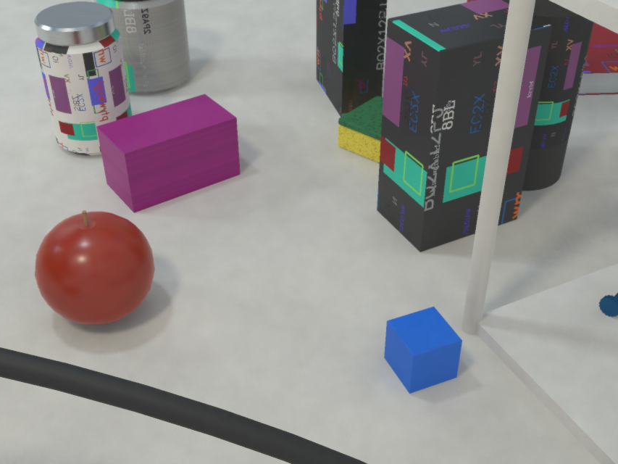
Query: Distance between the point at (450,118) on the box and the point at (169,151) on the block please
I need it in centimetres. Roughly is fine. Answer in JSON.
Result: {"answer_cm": 23}
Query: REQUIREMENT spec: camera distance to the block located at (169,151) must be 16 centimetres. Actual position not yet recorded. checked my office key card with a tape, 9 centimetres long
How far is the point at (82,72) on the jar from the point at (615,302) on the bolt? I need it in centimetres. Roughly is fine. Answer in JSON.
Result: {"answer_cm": 45}
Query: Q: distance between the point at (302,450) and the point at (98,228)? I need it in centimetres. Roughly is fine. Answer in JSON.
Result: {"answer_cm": 27}
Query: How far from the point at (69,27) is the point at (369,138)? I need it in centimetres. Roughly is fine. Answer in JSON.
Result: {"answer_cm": 26}
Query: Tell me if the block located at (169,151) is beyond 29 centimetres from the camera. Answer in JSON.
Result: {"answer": true}
